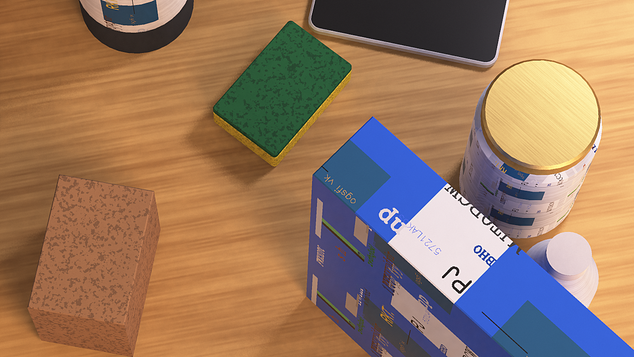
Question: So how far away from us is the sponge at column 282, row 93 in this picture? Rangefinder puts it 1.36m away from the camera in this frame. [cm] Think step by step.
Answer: Depth ~ 136.0 cm (from the question)
There's nothing to calculate: the depth is 136.0 cm.
